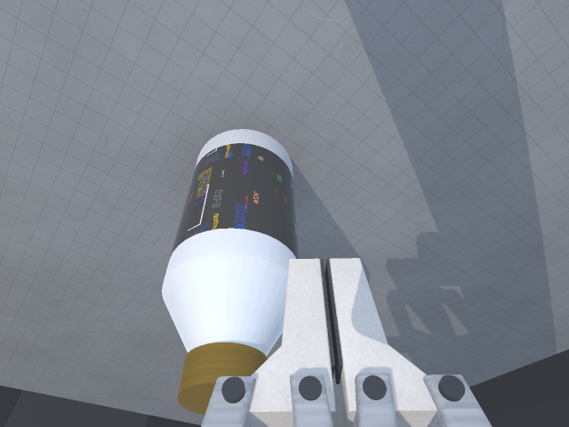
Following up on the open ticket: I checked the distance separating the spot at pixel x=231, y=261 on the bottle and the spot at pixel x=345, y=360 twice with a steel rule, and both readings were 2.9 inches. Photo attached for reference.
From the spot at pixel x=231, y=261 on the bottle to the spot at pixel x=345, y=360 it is 2.9 inches.
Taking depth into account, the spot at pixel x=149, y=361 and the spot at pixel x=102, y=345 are 2.5 inches apart.
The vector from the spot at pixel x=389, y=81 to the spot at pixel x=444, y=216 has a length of 5.2 inches.
